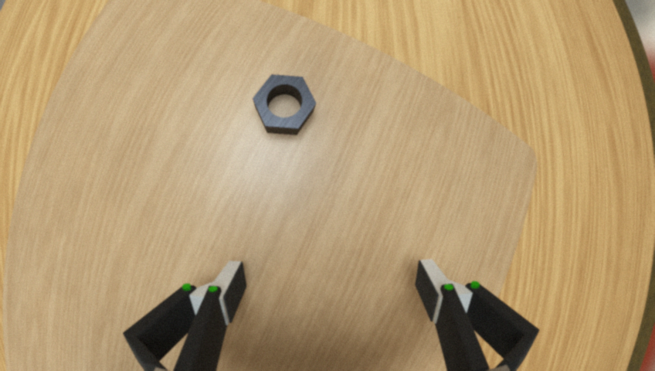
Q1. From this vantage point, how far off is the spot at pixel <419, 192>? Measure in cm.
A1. 18.5cm

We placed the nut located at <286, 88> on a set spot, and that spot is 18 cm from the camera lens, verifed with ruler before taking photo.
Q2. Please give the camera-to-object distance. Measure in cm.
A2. 18cm

